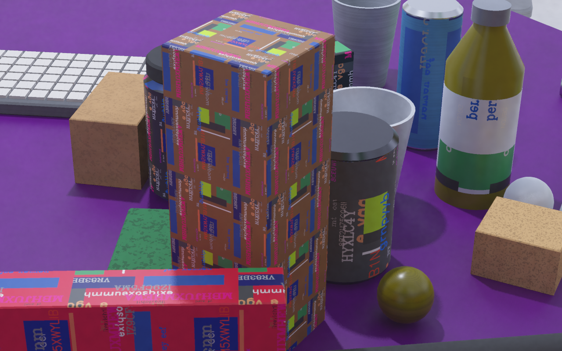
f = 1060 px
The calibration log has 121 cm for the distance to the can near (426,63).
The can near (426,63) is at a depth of 121 cm.
